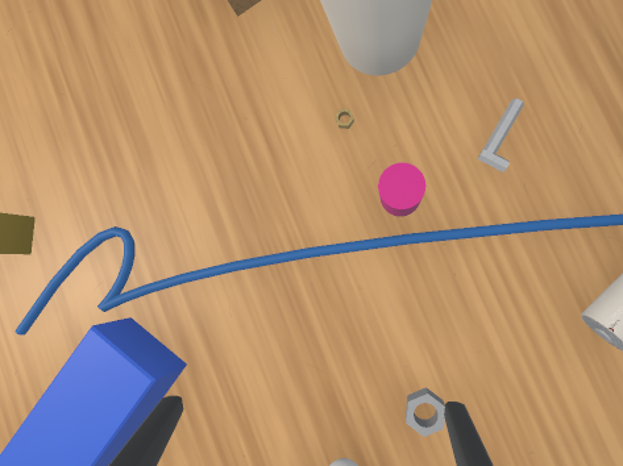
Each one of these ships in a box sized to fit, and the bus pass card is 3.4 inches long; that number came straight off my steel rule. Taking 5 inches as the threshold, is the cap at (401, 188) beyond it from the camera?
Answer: Yes
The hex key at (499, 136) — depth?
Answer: 7.8 inches
